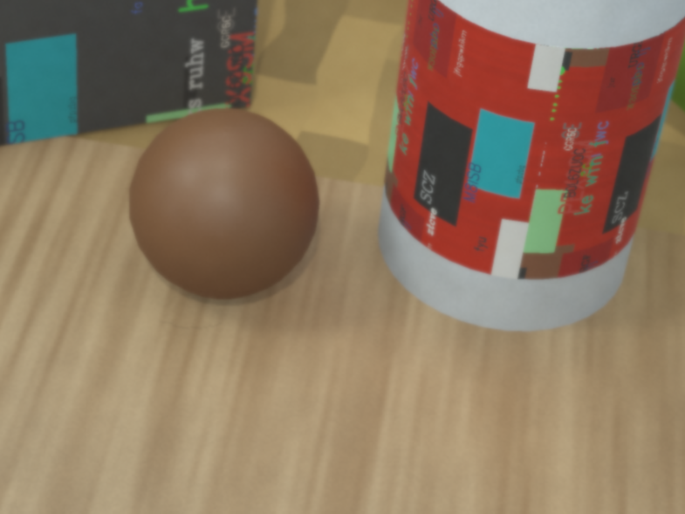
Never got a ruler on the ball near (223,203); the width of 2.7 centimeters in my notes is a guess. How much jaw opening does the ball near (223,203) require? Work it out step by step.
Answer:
Depth ≈ 35.9 cm
Edges: (129, 203), (318, 203)
Size in pixels = 318 - 129 = 189 px
Focal length ≈ 1760 px
Real size = depth · size in pixels / focal length = 35.9 · 189 / 1760 = 3.9 cm
